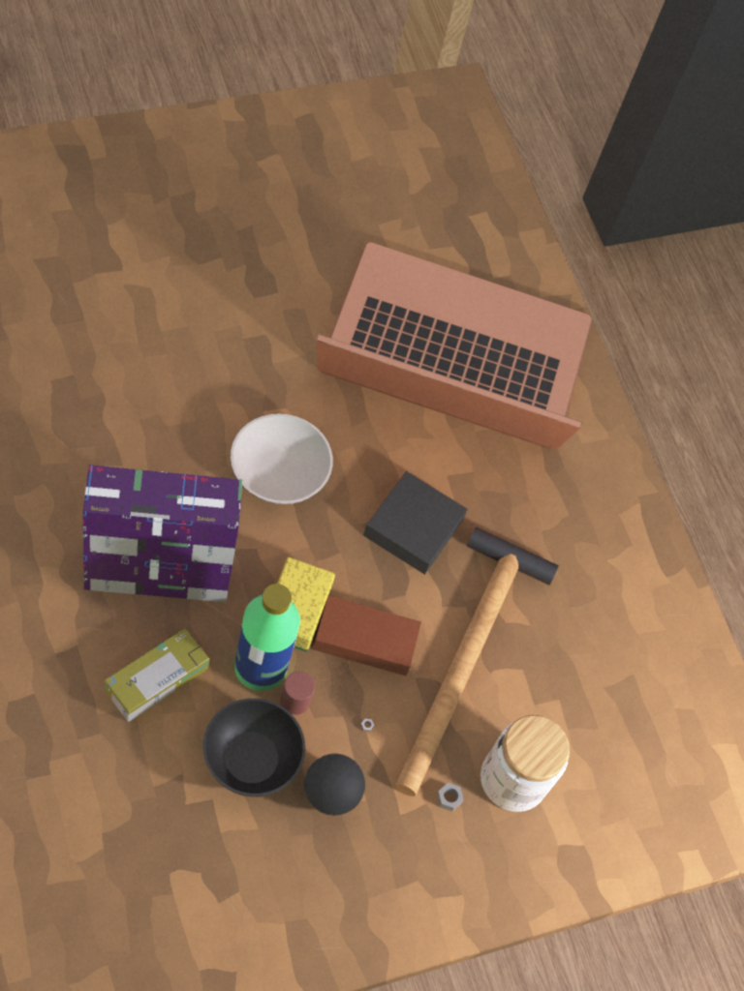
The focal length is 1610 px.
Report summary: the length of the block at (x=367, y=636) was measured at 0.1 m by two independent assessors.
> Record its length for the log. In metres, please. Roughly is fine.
0.1 m.
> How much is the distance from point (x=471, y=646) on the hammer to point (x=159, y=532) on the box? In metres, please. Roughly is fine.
0.4 m.
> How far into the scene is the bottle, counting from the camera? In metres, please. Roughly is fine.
1.5 m.
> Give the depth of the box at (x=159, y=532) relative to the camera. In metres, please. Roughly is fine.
1.5 m.
